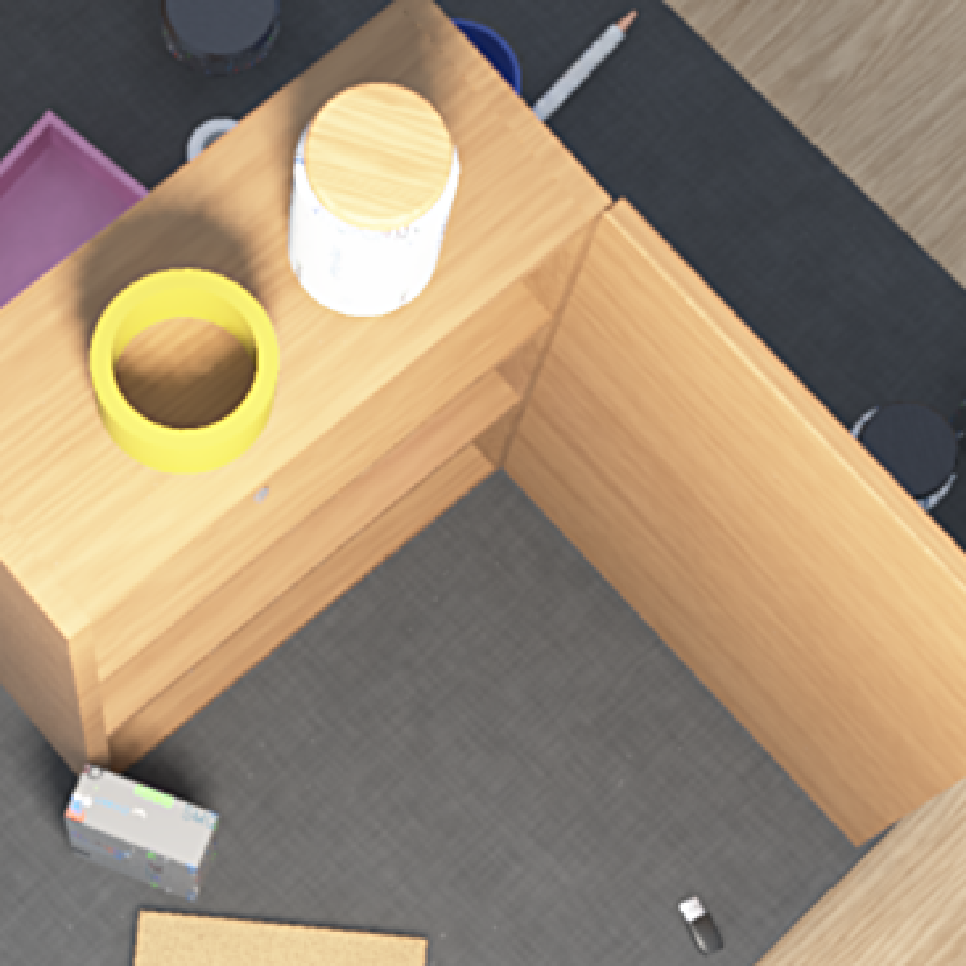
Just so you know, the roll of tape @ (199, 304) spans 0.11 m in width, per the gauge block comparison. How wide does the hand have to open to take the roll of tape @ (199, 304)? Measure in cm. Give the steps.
Real size = 11.0 cm (your figure)
There's nothing to calculate: the width is 11.0 cm.
